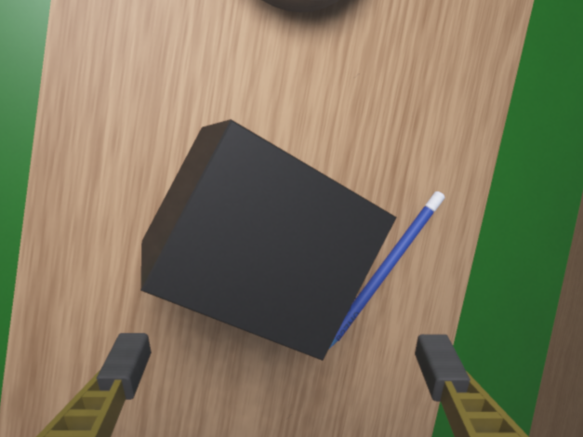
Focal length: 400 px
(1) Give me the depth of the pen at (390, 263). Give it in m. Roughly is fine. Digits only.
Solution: 0.29
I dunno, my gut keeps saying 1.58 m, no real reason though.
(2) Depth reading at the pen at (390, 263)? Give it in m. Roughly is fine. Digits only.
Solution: 0.29
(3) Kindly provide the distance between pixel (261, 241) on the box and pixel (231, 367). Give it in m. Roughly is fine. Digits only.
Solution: 0.14
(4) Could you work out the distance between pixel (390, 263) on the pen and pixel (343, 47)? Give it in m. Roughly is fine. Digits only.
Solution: 0.15
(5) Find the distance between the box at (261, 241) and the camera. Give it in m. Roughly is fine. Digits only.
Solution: 0.17
